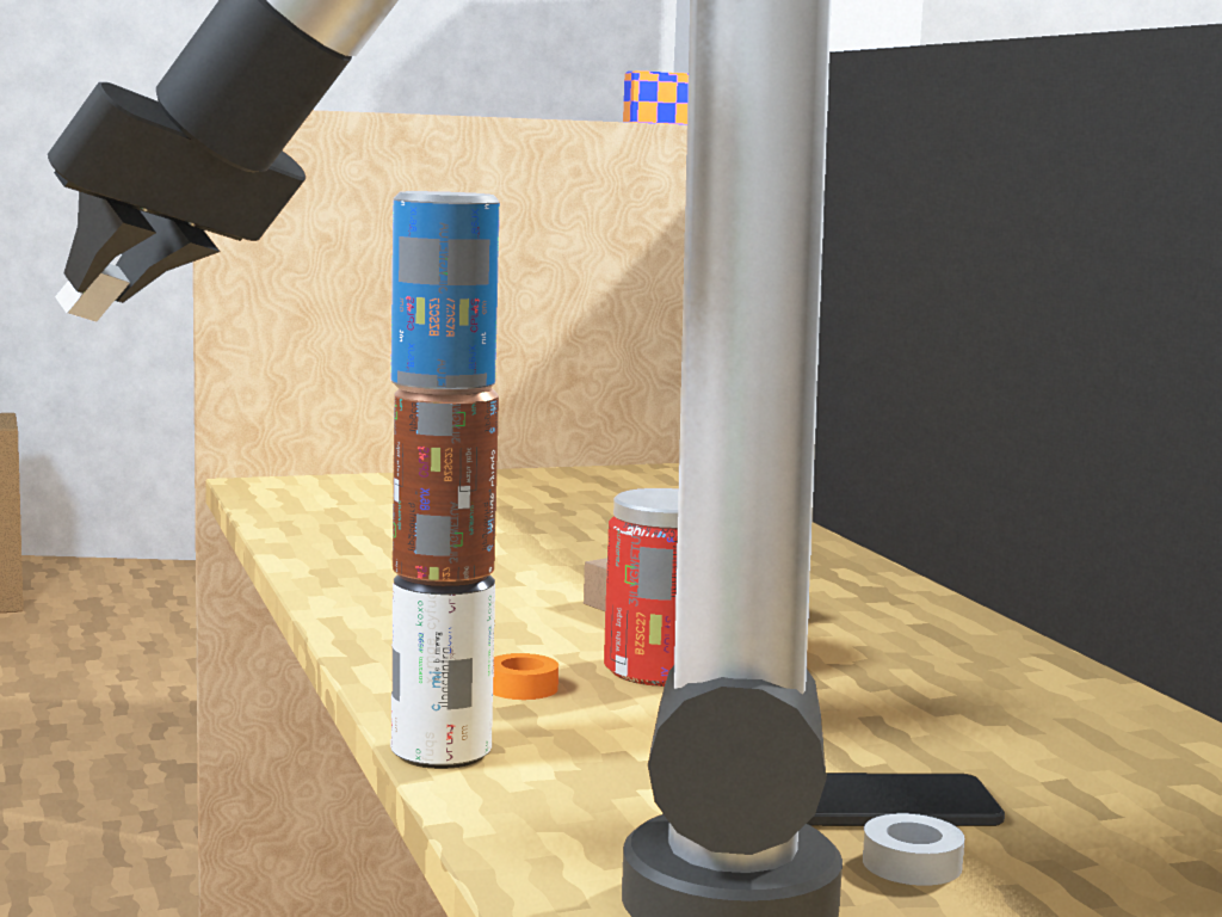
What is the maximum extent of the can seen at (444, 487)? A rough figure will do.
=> Approx. 12cm.
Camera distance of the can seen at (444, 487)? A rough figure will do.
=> Approx. 107cm.
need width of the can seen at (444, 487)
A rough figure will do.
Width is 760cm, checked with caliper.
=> About 6cm, going by the photo. Is 760cm a typo?
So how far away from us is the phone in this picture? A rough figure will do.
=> Approx. 106cm.
